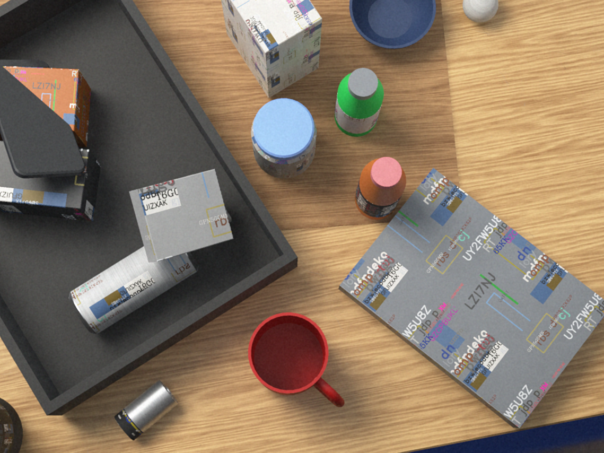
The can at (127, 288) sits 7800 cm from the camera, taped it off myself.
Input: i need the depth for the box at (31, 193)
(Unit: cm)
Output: Roughly 117 cm.
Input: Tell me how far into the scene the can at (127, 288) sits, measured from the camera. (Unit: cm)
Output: That 7800 cm doesn't fit this picture. I'd estimate 118 cm.
